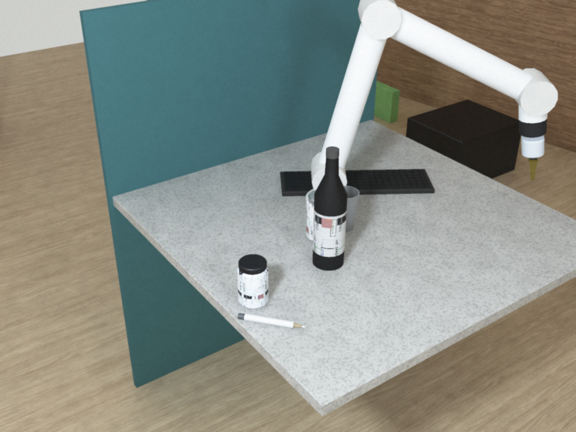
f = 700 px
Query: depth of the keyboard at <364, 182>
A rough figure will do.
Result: Roughly 2 m.
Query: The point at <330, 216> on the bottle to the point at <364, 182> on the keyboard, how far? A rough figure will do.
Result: It's about 0.5 m.
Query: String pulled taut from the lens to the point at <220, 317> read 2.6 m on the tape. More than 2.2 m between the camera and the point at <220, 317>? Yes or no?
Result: Yes.
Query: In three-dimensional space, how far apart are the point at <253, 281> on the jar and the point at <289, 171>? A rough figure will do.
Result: 0.7 m
